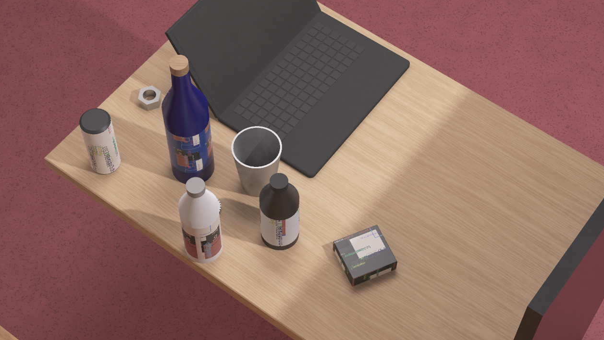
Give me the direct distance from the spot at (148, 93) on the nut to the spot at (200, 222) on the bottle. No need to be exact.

Approximately 0.4 m

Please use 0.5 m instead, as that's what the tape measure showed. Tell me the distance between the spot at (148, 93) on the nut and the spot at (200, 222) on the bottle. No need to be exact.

0.5 m

